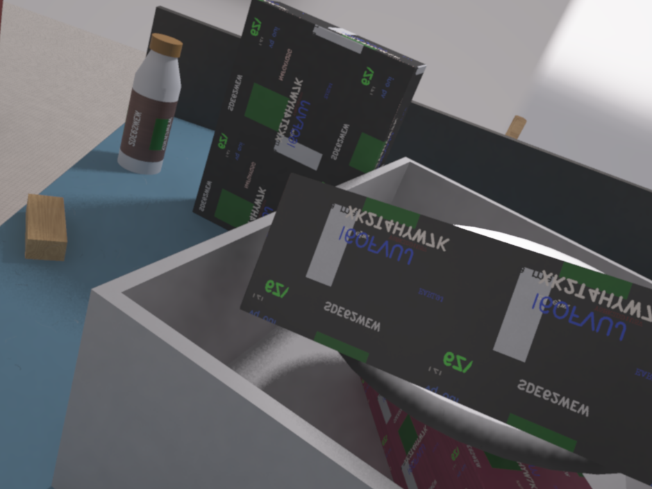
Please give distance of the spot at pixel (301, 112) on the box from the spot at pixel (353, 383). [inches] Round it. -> 9
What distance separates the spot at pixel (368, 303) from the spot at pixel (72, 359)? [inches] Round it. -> 8
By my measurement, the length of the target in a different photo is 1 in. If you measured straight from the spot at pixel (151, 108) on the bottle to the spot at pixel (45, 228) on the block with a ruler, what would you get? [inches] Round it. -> 8
